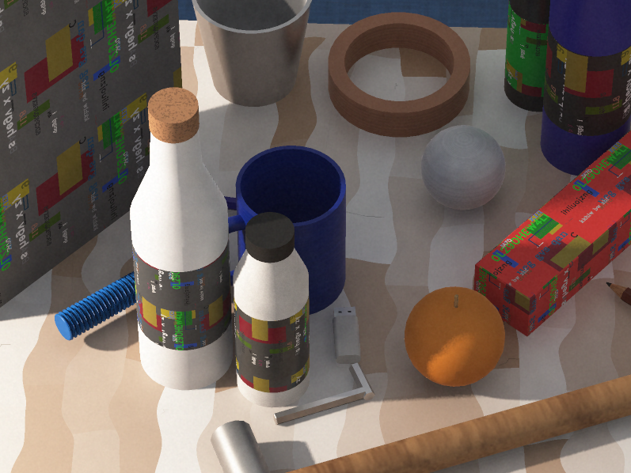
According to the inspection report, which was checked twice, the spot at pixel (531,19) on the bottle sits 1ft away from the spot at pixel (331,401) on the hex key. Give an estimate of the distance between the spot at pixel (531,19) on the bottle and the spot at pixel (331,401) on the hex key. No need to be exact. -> 1ft
